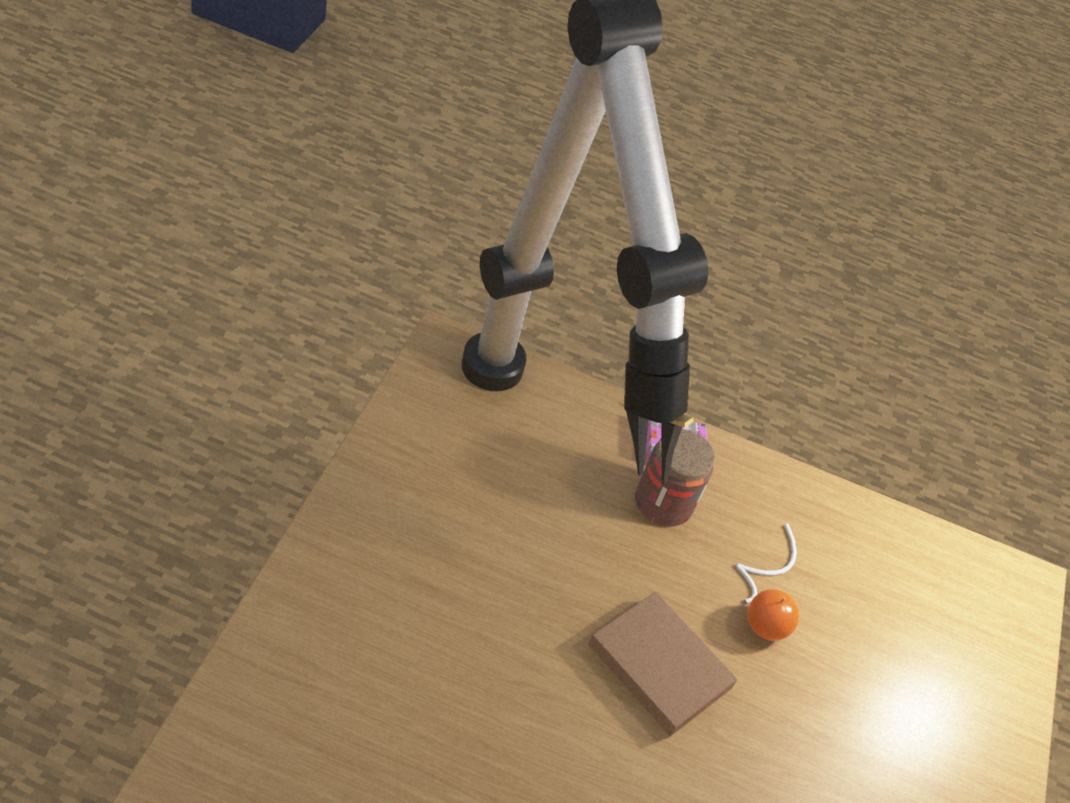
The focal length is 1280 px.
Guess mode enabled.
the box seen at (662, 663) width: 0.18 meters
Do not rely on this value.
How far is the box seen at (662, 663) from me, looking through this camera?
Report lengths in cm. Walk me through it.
True span ≈ 14.7 cm
Edge pixels: (621, 615), (704, 709)
Span in pixels = √((704 - 621)² + (709 - 615)²) = 125 px
Depth = focal length × true span / span in pixels = 1280 × 14.7 / 125 = 150.5 cm
